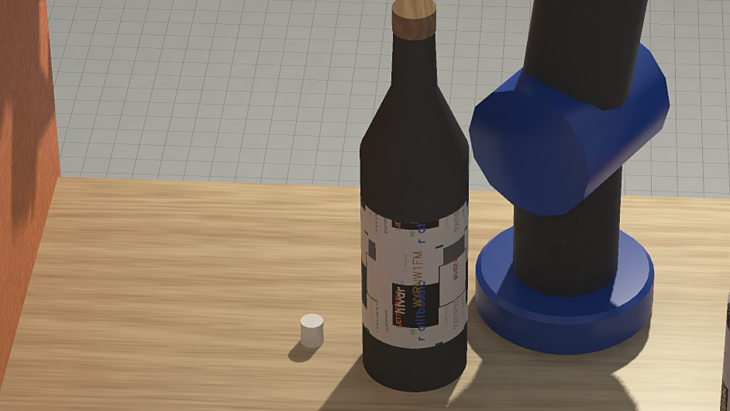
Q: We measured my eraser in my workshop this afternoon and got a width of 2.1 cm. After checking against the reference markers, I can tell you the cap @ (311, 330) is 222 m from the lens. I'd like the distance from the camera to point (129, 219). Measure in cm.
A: 237 cm
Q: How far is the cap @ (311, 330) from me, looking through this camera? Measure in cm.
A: I think there's been a mix-up: it looks like 222 cm, not 222 m.
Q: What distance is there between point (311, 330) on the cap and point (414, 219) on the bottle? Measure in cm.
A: 16 cm
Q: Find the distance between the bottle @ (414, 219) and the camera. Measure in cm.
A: 210 cm
